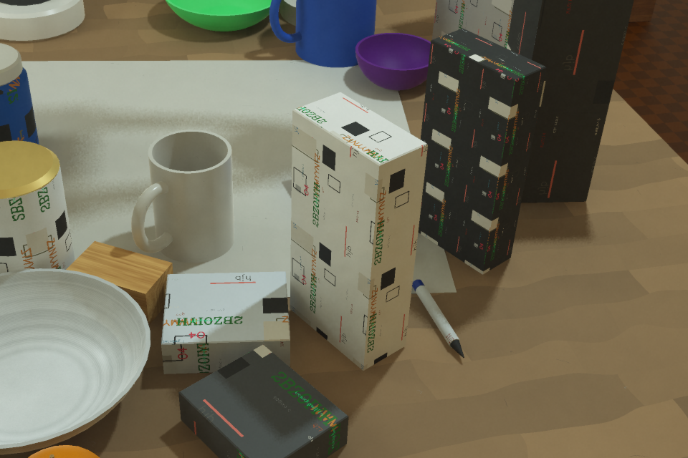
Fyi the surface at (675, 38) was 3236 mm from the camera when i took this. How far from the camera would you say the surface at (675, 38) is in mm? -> 3236 mm
